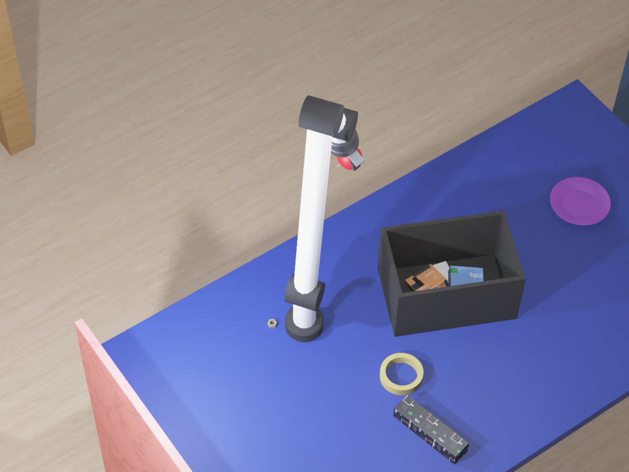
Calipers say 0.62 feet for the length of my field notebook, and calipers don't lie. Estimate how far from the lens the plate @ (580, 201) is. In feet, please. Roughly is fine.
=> 13
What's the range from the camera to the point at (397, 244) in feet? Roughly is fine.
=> 12
